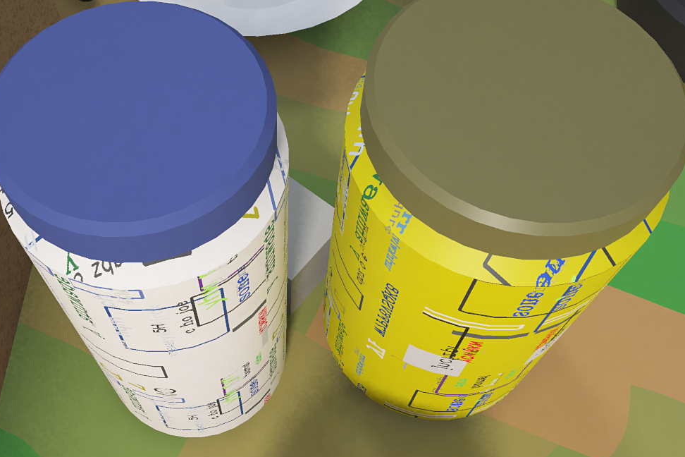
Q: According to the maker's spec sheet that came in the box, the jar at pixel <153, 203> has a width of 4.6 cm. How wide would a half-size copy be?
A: 2.3 cm
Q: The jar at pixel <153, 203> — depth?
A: 11.6 cm
